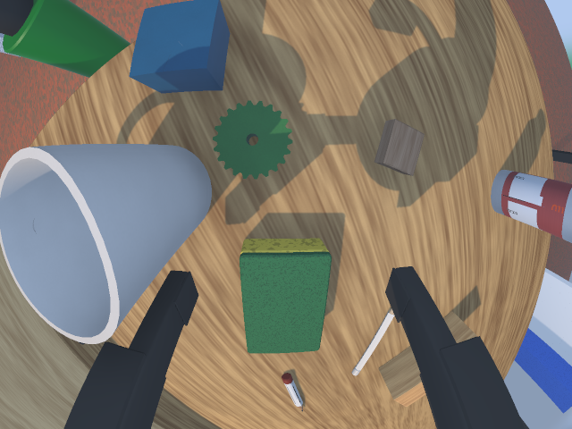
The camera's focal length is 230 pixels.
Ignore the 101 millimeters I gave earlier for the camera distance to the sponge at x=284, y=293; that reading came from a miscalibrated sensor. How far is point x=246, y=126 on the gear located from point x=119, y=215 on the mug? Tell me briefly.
Around 92 millimeters, point to point.
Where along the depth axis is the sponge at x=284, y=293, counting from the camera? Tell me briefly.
Depth: 146 millimeters.
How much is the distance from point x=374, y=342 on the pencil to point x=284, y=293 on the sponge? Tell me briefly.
approx 132 millimeters
